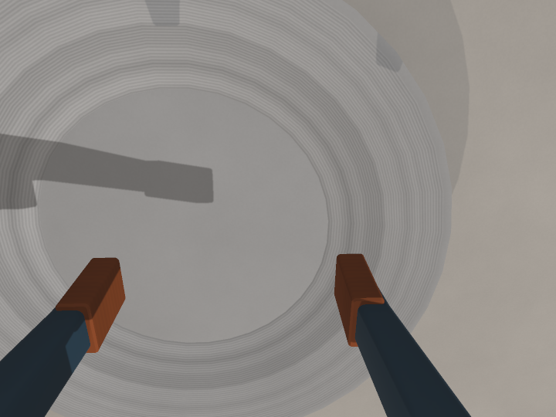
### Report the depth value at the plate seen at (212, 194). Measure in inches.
6.5 inches.

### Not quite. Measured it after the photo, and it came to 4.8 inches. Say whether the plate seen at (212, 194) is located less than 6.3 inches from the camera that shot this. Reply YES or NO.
YES.

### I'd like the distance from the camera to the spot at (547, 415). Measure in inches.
6.9 inches.

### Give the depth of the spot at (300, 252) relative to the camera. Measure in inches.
5.2 inches.

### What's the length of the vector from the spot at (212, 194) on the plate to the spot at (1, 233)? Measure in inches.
2.5 inches.

